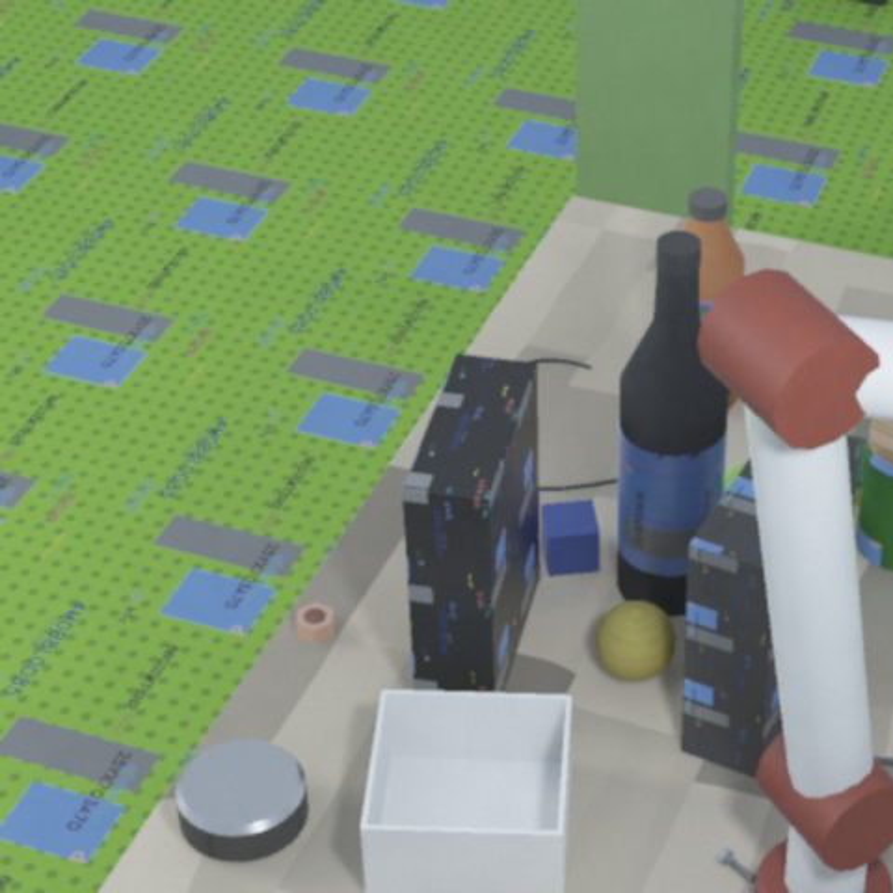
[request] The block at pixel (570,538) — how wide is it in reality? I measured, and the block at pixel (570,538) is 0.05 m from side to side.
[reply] 0.05 m
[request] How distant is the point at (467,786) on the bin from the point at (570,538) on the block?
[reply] 0.27 m
